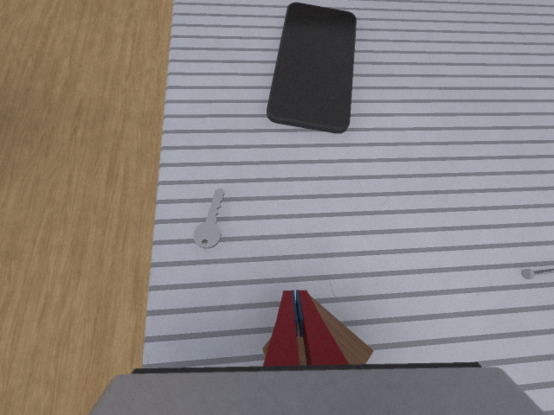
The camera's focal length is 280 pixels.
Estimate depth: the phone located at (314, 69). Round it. approx. 25 cm
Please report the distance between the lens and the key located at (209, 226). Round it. approx. 19 cm
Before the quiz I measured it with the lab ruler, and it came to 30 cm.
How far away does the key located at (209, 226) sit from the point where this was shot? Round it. 30 cm
